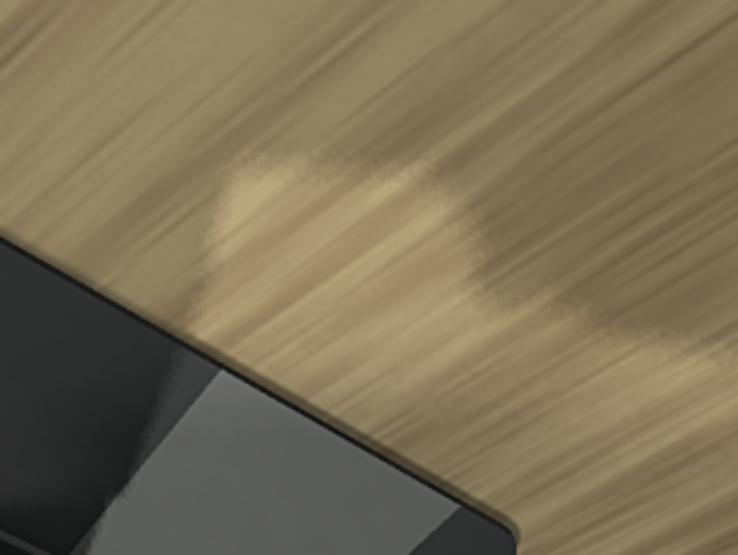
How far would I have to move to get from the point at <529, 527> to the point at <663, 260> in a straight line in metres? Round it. 0.03 meters.
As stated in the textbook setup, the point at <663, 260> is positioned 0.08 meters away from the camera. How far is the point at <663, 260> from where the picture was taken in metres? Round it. 0.08 meters.
